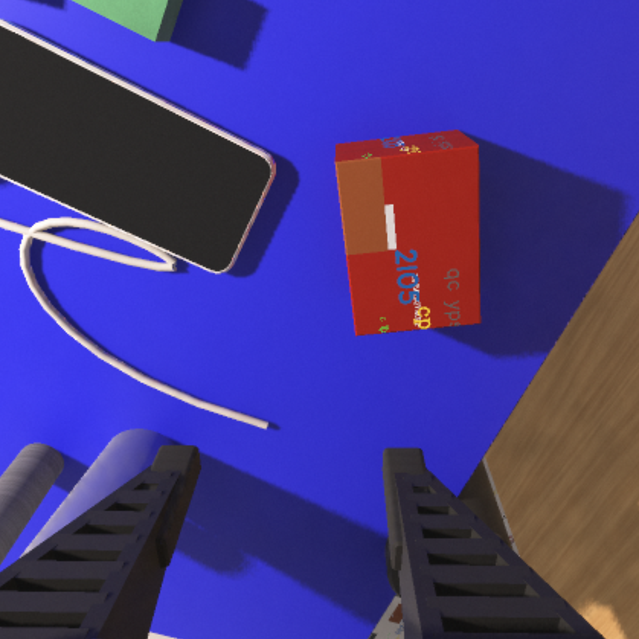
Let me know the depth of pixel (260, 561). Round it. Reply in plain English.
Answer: 41 centimeters or so.
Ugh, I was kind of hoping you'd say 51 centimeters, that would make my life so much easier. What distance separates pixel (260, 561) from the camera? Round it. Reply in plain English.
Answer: The camera is 41 centimeters from pixel (260, 561).
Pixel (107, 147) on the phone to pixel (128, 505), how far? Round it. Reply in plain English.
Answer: 21 centimeters
